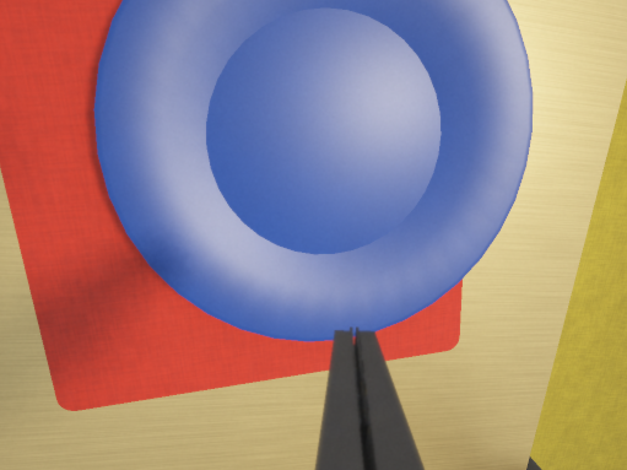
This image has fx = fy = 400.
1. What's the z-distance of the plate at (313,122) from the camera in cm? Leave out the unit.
23.4
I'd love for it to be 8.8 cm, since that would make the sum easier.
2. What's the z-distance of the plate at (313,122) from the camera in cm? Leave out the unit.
23.4
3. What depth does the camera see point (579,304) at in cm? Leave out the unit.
138.2
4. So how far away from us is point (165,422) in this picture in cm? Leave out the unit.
27.4
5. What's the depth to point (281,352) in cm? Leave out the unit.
27.6
